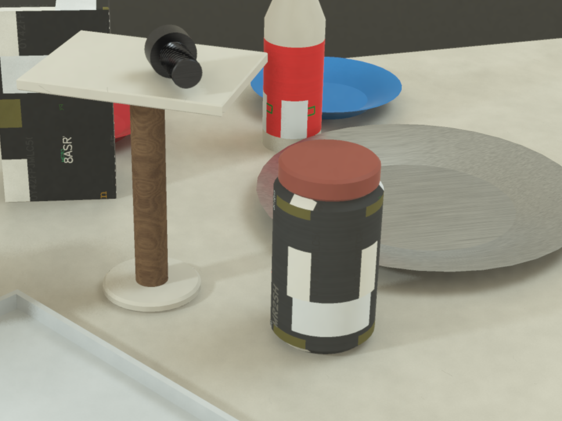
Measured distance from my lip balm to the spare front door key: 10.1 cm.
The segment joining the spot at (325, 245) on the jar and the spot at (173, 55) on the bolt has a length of 15.2 cm.
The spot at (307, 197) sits 78.7 cm from the camera.
